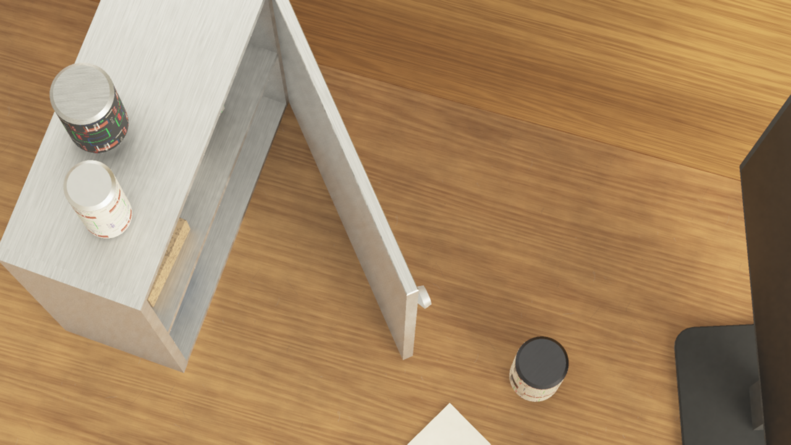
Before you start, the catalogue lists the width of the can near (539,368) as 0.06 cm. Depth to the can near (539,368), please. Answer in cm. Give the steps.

0.06 cm can't be right, so I'll go by the picture.
Actual span: about 6.3 cm
Opposite edges: (515, 357), (561, 380)
Span in pixels = sqrt((561 - 515)^2 + (380 - 357)^2) = 51 px
Focal length: about 1920 px
Distance from the camera = focal length * actual span / span in pixels = 1920 * 6.3 / 51 = 237.2 cm
